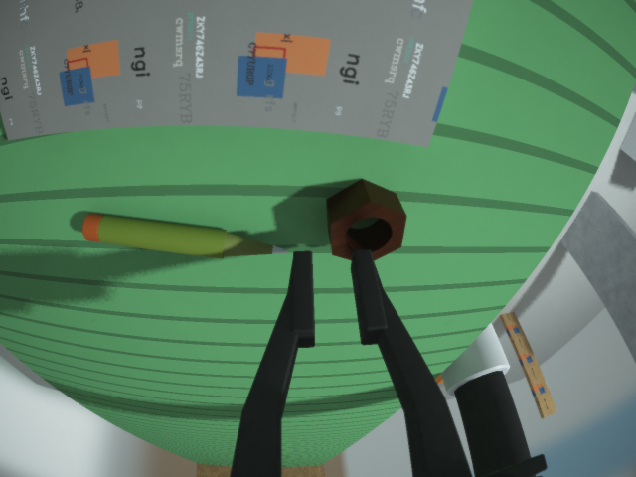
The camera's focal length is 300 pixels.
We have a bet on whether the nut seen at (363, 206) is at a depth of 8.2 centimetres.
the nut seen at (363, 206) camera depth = 11.6 centimetres.
